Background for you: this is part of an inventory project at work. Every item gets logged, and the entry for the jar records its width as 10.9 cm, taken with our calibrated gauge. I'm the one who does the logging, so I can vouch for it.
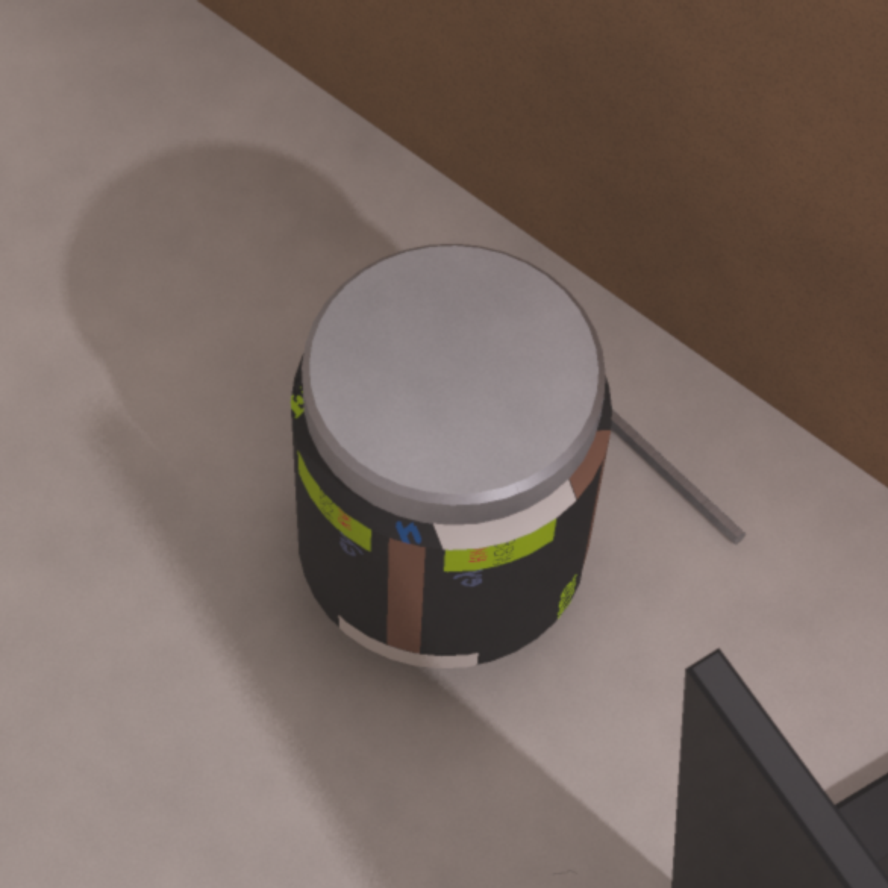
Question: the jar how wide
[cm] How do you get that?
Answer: True size = 10.9 cm (as stated)
No estimate is needed, so the answer is 10.9 cm.
